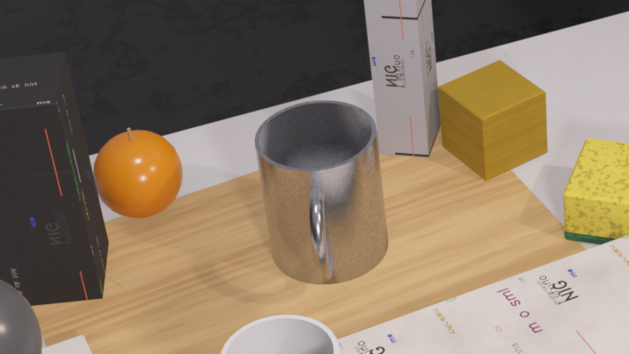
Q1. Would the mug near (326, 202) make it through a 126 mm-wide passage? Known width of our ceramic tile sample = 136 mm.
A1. yes

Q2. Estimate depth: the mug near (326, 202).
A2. 1115 mm

